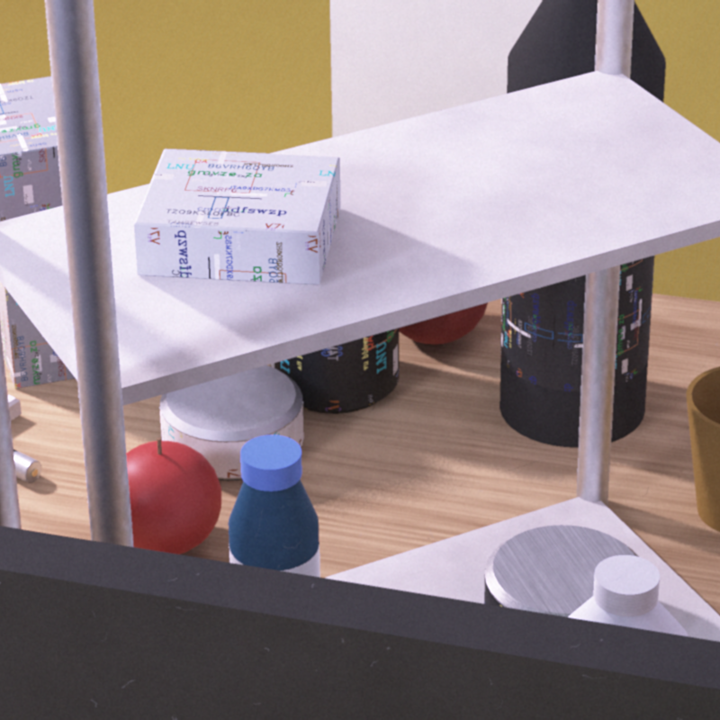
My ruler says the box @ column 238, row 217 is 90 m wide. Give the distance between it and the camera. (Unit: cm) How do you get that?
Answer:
90 m can't be right, so I'll go by the picture.
True span: about 9.0 cm
Endpoints: (139, 211), (336, 221)
Span in the image = sqrt((336 - 139)^2 + (221 - 211)^2) = 197 px
Focal length: about 2500 px
Depth = focal length * true span / span in the image = 2500 * 9.0 / 197 = 114.2 cm
